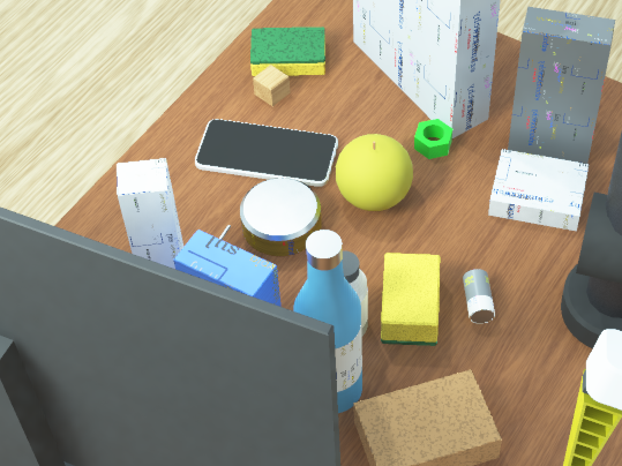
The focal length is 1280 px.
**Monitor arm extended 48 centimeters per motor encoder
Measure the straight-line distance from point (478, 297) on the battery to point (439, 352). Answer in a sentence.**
From point (478, 297) on the battery to point (439, 352) it is 6.8 centimeters.

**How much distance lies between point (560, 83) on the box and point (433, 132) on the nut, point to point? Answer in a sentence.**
A string stretched from point (560, 83) on the box to point (433, 132) on the nut would measure 17.6 centimeters.

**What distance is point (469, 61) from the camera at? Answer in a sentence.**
Seen from the camera, point (469, 61) lies at a depth of 135.6 centimeters.

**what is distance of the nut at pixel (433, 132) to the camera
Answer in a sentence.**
The nut at pixel (433, 132) sits 143.7 centimeters from the camera.

